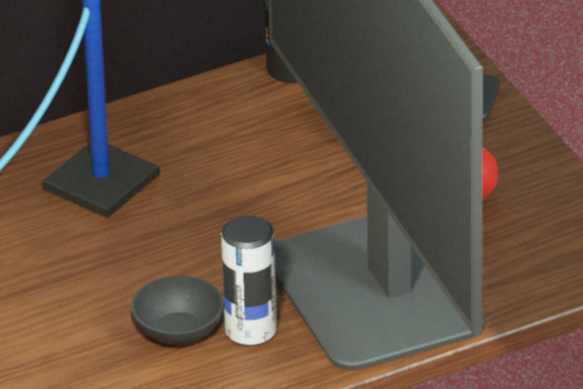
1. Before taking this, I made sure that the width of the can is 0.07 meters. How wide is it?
0.07 meters
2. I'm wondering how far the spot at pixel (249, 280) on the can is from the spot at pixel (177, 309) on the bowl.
about 0.17 meters
